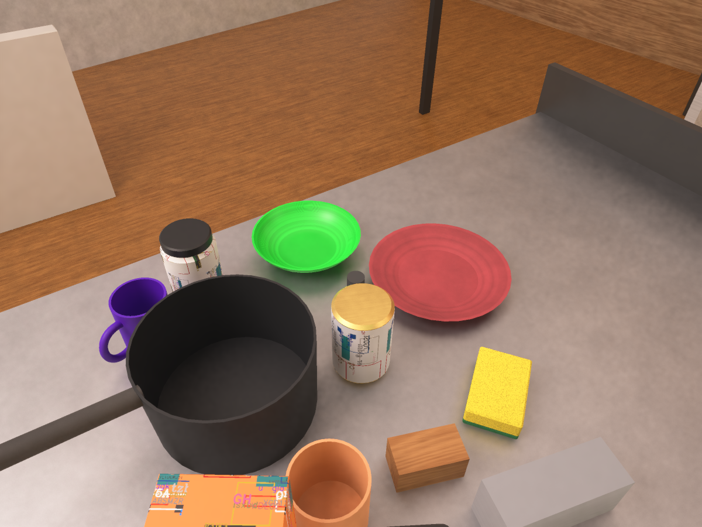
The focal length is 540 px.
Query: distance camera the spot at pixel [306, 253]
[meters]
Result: 0.845
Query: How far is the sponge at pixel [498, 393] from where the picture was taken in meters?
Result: 0.632
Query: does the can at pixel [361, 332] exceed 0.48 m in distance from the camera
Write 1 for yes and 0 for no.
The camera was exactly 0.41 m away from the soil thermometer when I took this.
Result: 1
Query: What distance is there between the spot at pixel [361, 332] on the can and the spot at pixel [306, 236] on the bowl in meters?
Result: 0.311
